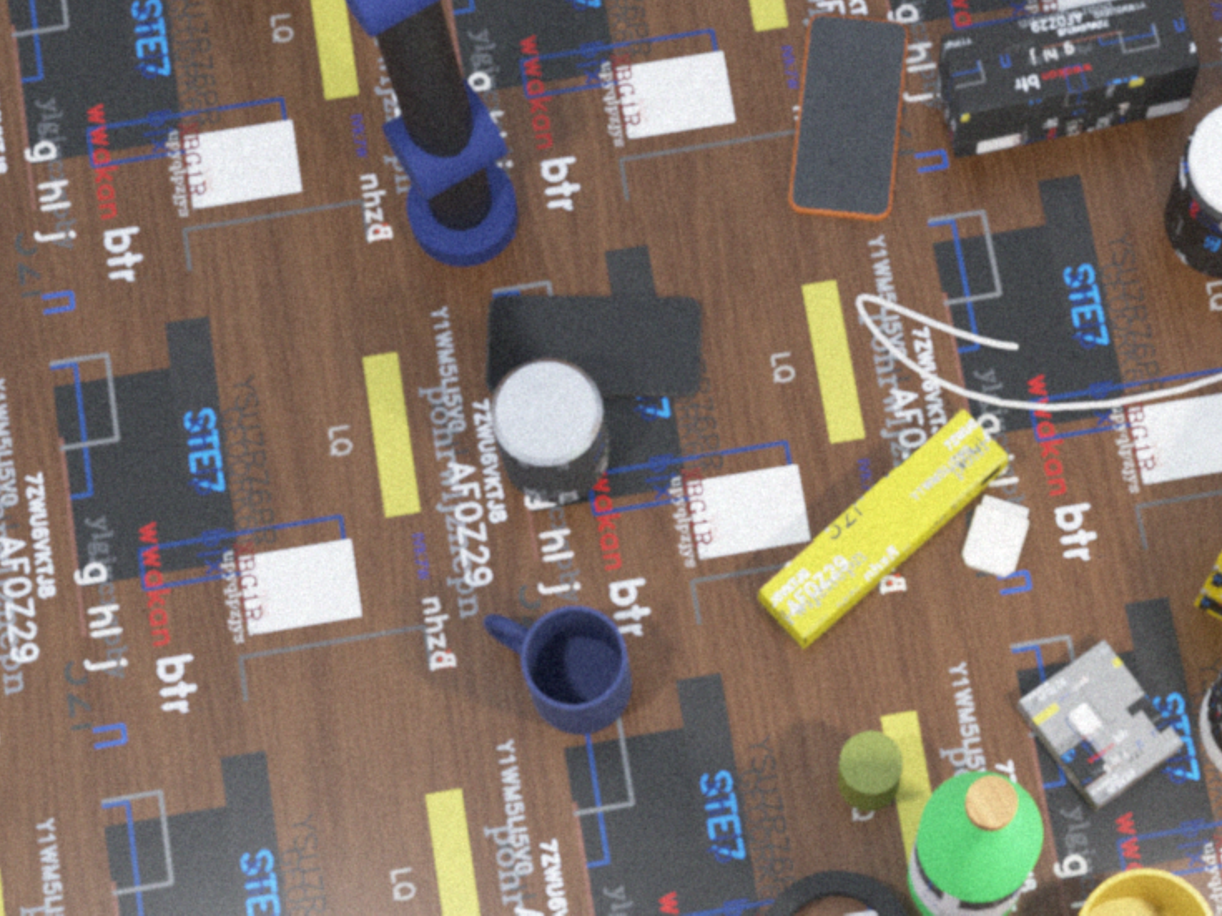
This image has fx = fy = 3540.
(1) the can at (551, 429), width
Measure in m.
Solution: around 0.07 metres
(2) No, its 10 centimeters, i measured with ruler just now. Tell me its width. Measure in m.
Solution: 0.1 metres
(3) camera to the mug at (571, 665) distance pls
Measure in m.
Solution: around 3.32 metres
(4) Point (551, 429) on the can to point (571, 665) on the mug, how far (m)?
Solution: around 0.24 metres
